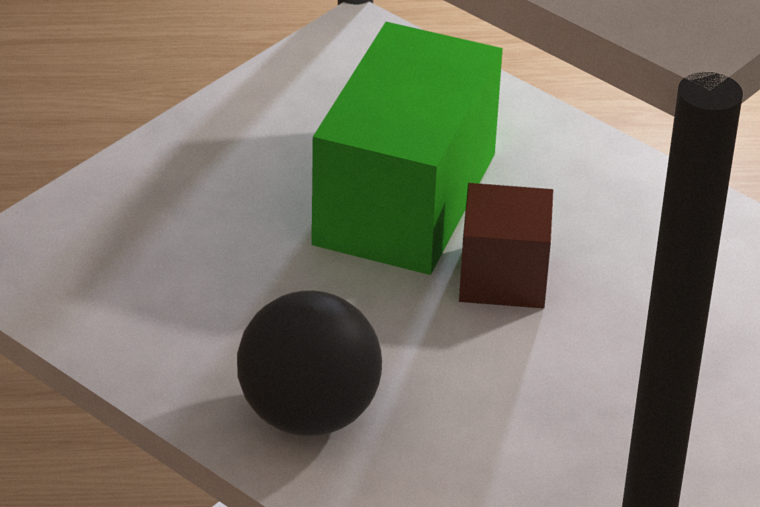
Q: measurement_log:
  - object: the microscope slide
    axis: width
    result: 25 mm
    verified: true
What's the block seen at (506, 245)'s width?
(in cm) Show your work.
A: Distance ≈ 98.0 cm
Endpoints: (463, 242), (549, 248)
Size in pixels = √((549 − 463)² + (248 − 242)²) = 86 px
Focal length ≈ 2380 px
True size = distance × size in pixels / focal length = 98.0 × 86 / 2380 = 3.5 cm
